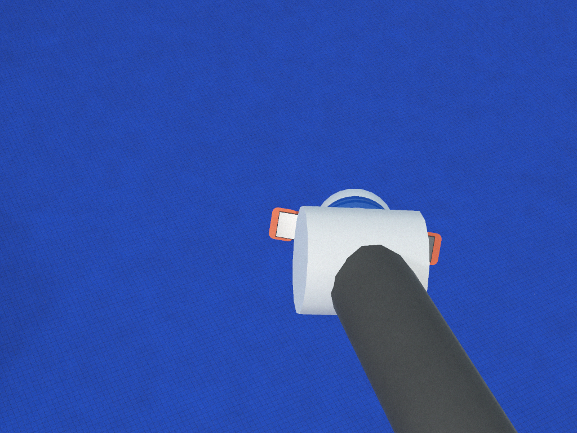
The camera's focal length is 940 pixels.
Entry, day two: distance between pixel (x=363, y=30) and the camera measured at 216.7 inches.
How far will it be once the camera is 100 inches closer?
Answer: 116.7 inches
